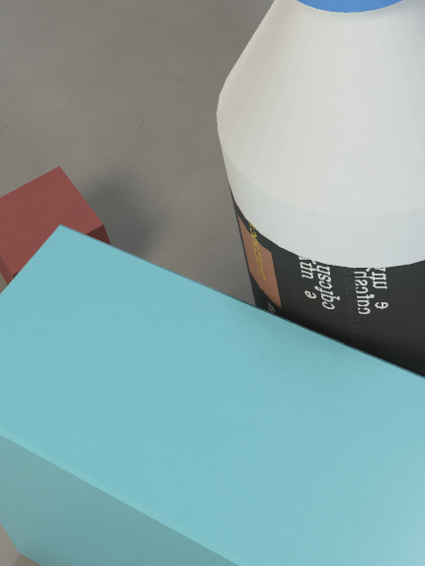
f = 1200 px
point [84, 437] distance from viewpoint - 245 millimeters.
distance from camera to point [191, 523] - 230 millimeters.
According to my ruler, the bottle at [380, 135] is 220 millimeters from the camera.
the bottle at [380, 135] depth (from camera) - 220 millimeters.
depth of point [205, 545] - 225 millimeters.
